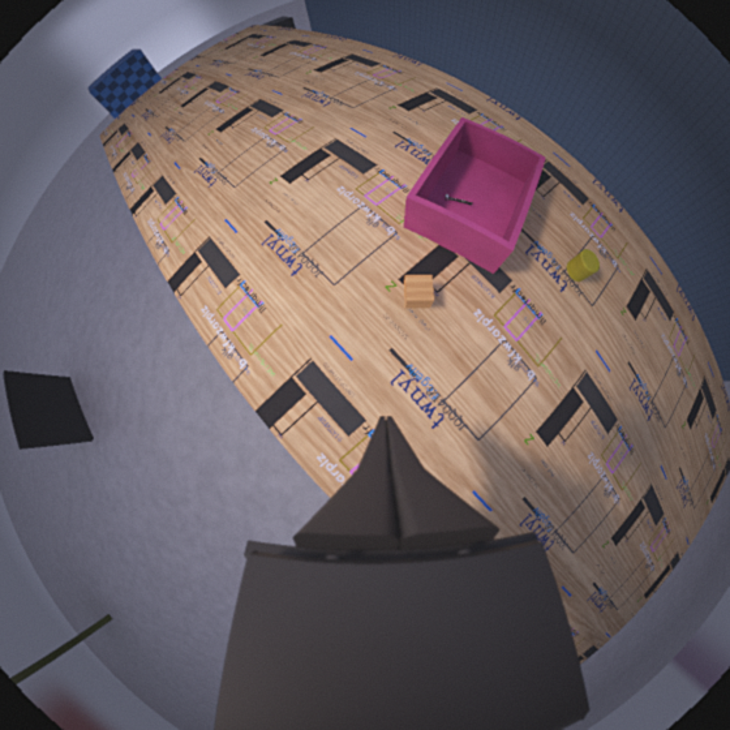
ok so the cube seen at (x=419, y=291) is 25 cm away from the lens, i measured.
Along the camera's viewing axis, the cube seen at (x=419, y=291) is 25 cm out.
